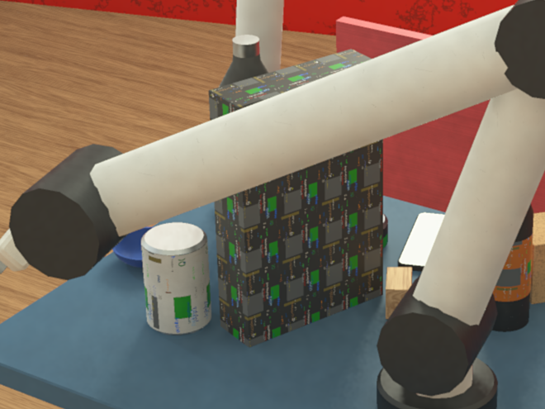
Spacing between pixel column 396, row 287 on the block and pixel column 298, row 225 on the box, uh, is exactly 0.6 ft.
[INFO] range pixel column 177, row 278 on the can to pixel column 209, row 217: 1.3 ft
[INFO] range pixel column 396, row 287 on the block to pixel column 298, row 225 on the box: 0.6 ft
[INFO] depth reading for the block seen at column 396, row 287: 7.9 ft
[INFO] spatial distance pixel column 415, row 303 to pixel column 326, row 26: 15 ft
